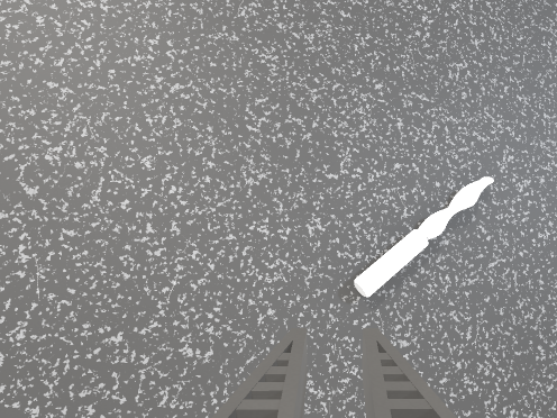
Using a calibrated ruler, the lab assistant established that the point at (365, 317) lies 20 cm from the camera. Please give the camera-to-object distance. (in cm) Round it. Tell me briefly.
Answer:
It's 20 cm away.
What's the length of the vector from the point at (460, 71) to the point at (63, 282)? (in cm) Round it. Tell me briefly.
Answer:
It comes to 23 cm.
